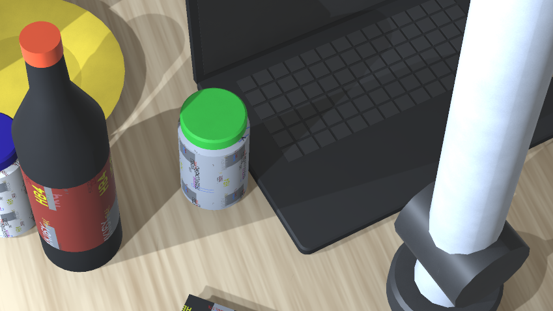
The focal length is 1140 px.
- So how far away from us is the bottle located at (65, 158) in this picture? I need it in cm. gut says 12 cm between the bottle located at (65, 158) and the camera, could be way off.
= 90.5
